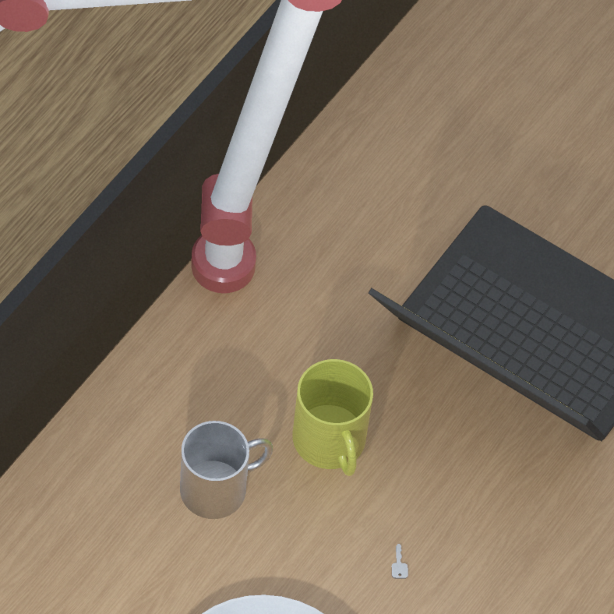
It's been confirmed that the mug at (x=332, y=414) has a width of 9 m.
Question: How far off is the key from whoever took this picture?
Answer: 335 centimetres.

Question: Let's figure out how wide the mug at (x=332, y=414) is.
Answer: It looks closer to 9 centimetres, so I'd double-check that 9 m.

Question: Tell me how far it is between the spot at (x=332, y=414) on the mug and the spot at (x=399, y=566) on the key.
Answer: 22 centimetres.

